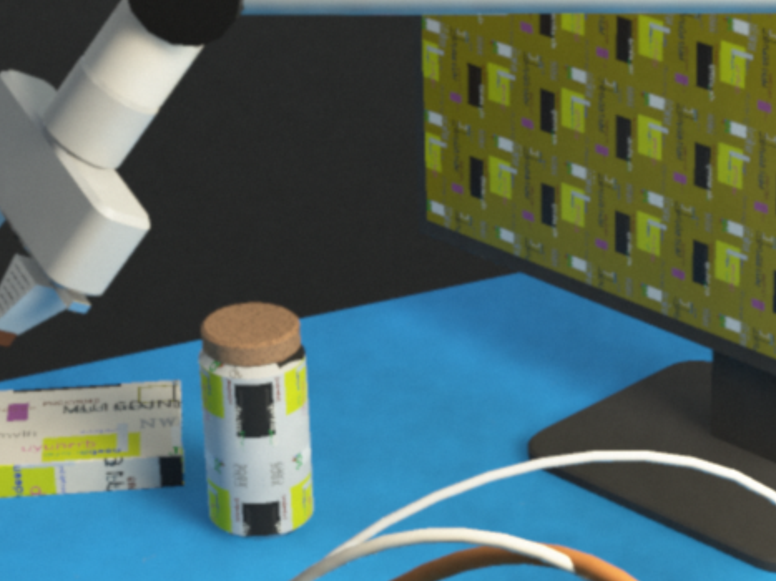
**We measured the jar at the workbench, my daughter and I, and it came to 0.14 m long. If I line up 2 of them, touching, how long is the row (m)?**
0.28 m

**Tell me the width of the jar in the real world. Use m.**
about 0.06 m

